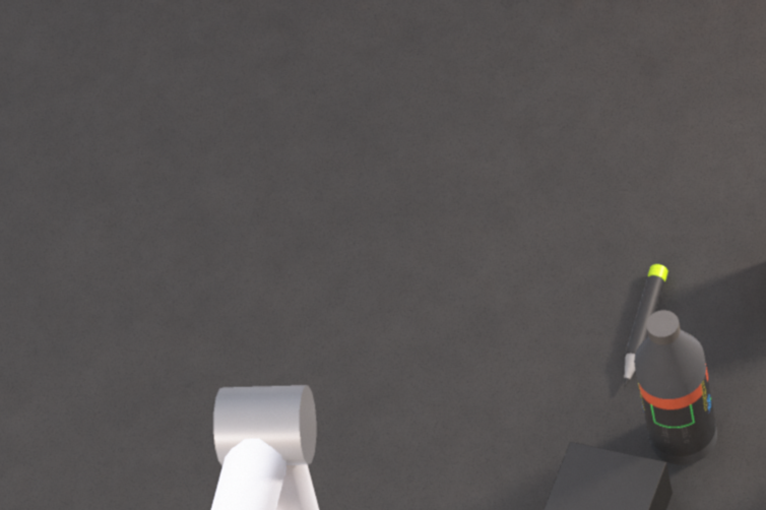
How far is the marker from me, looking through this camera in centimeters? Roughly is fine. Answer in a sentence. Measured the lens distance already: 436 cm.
The depth is 436 cm.
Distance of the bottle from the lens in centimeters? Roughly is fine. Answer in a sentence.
The camera is 412 cm from the bottle.
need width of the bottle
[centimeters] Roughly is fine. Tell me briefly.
8 cm wide.
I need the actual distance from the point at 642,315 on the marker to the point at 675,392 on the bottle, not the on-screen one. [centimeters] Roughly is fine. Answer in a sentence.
It comes to 26 cm.
